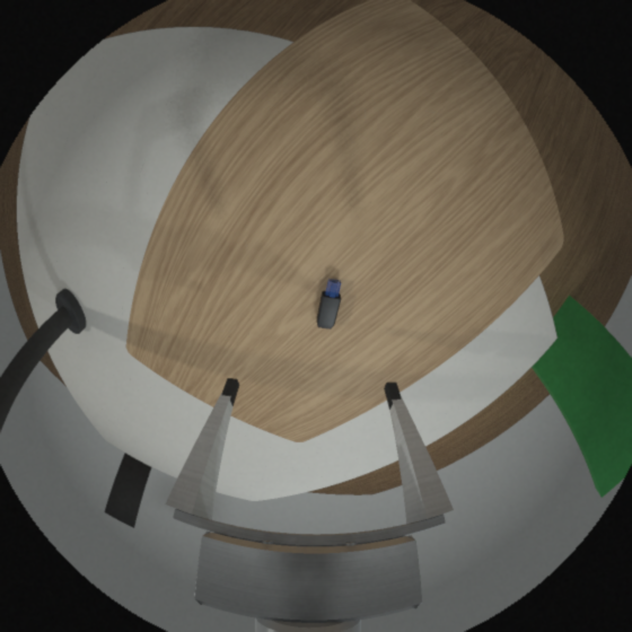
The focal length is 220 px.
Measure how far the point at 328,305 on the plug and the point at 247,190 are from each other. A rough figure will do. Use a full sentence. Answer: The distance from the point at 328,305 on the plug to the point at 247,190 is 13 cm.
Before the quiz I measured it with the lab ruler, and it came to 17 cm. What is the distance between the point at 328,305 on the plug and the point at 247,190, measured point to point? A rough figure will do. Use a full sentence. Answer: The Euclidean distance from the point at 328,305 on the plug to the point at 247,190 measures 17 cm.
